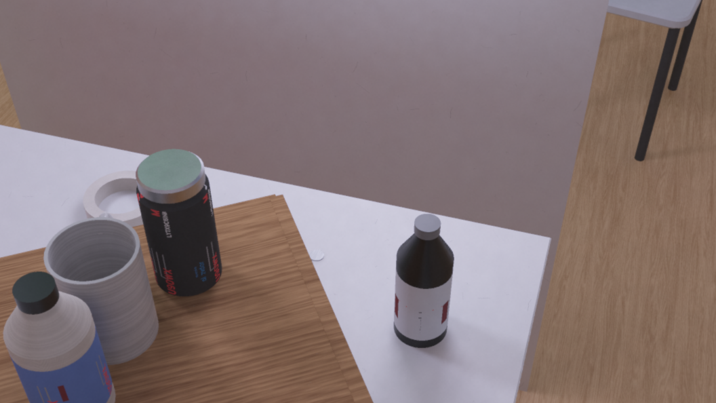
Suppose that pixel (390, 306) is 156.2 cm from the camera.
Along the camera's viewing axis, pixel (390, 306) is 156.2 cm out.
